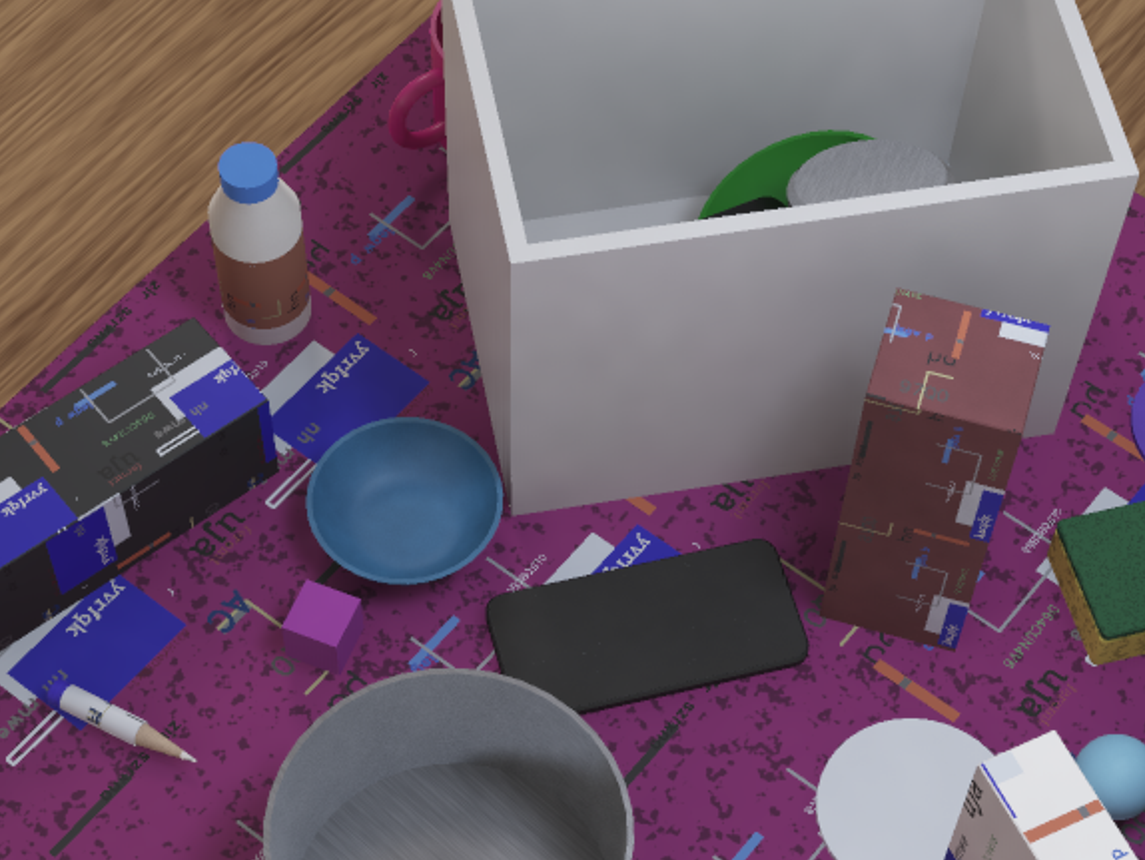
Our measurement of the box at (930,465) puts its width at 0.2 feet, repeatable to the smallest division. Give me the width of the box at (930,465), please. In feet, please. 0.2 feet
